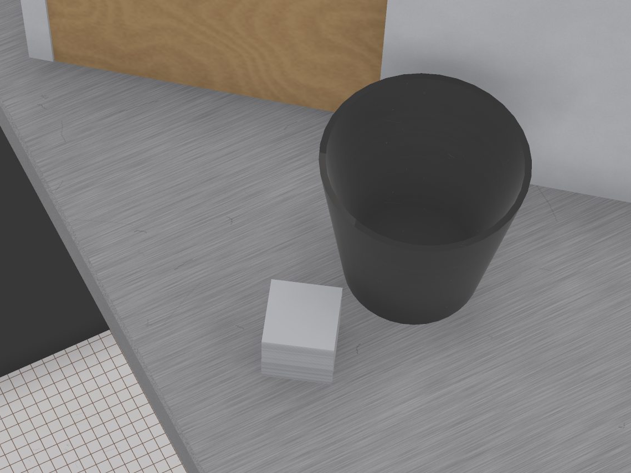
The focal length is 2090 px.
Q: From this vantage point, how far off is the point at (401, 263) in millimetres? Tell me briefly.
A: I'd estimate 889 millimeters.
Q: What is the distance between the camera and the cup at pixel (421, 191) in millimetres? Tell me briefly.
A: The depth is 975 millimeters.
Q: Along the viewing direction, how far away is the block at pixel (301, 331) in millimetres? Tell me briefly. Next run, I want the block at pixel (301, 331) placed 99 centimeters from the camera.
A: Maybe 916 millimeters.
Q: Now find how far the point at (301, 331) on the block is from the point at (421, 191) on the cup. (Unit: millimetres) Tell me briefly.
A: roughly 103 millimeters
